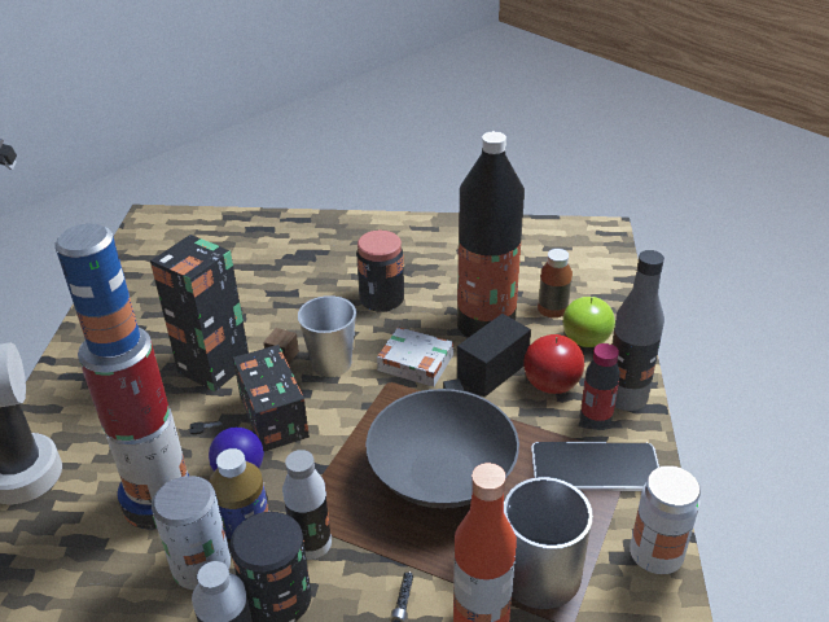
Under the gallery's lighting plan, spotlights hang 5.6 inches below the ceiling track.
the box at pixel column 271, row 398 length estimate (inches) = 5.1
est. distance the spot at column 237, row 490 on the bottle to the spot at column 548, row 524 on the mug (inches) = 13.8
